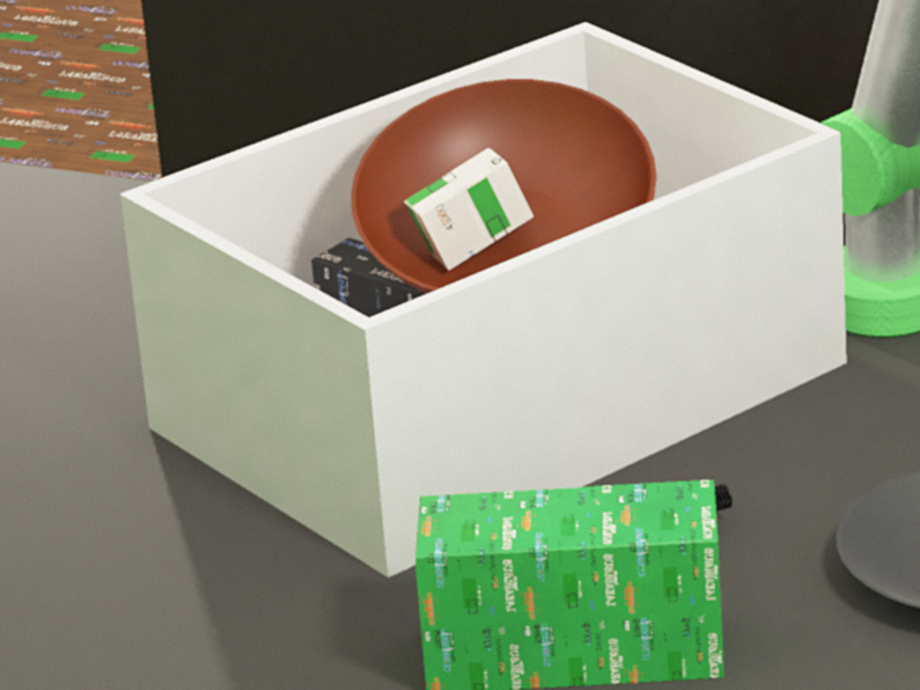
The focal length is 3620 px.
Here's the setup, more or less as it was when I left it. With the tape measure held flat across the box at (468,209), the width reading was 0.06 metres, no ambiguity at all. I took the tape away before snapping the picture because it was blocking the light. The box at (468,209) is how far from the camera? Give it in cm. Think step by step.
True size = 6.0 cm (your figure)
Endpoints: (424, 237), (515, 180)
Size in the image = √((515 - 424)² + (237 - 180)²) = 107 px
Depth = focal length × true size / size in the image = 3620 × 6.0 / 107 = 203.0 cm
